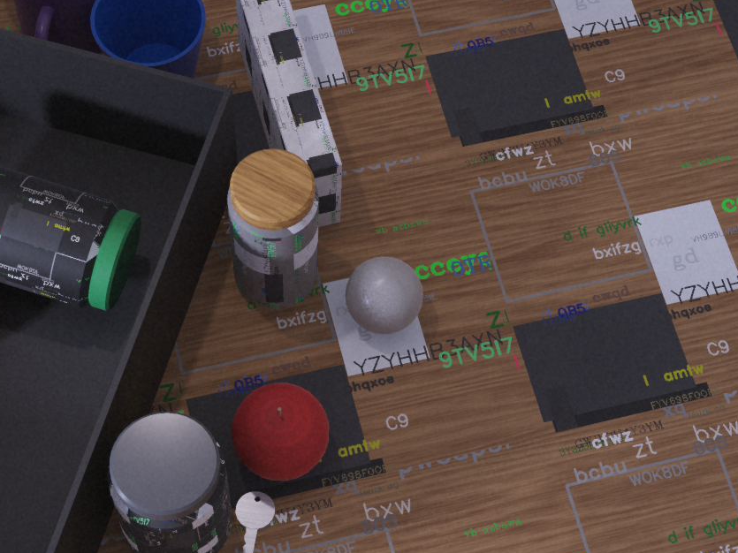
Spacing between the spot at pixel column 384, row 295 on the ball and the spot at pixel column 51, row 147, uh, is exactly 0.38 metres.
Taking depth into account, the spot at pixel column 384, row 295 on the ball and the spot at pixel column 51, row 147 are 0.38 metres apart.
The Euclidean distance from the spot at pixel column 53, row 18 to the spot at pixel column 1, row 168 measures 0.196 metres.
